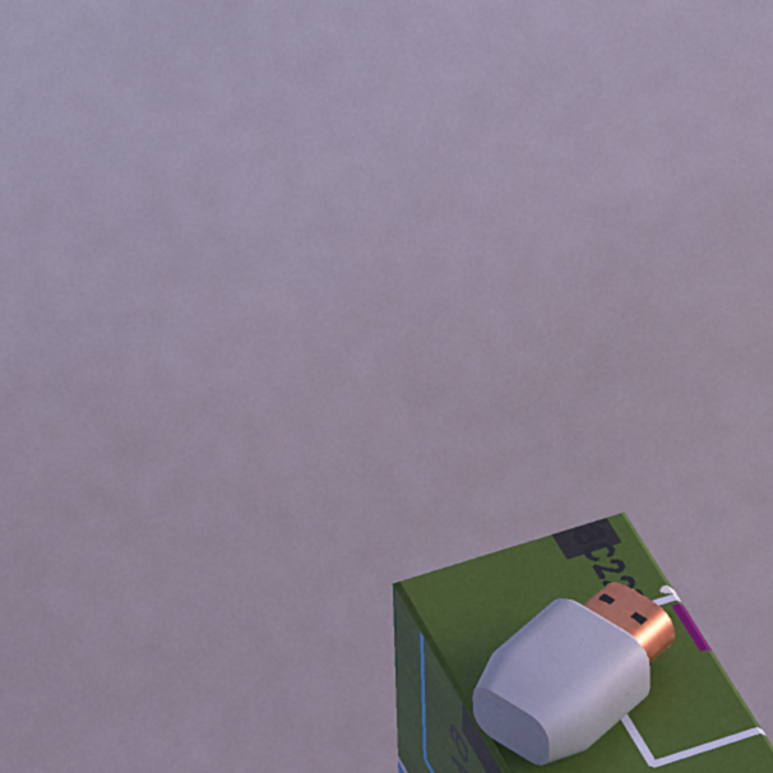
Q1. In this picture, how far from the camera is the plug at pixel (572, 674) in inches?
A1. 27

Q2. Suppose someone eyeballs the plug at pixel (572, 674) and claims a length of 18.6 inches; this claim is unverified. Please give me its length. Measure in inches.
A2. 1.1

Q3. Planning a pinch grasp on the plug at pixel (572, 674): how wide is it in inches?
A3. 0.7

